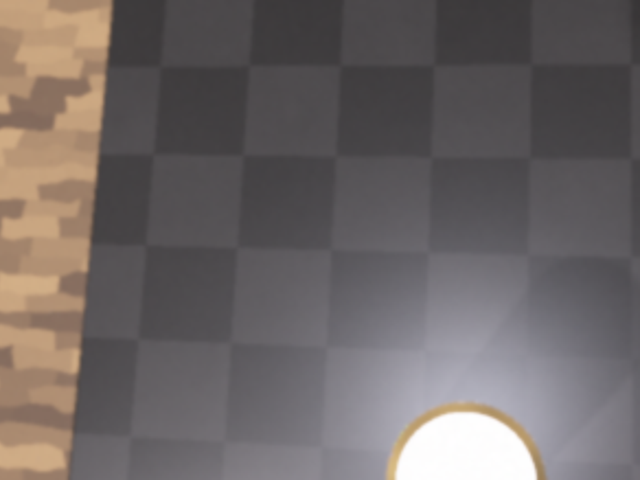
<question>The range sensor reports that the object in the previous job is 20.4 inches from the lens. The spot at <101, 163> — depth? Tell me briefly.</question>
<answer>About 19.8 inches.</answer>
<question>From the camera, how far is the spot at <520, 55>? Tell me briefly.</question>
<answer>Somewhere near 18.8 inches.</answer>
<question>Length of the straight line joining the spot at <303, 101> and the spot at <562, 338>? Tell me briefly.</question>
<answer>About 6.8 inches.</answer>
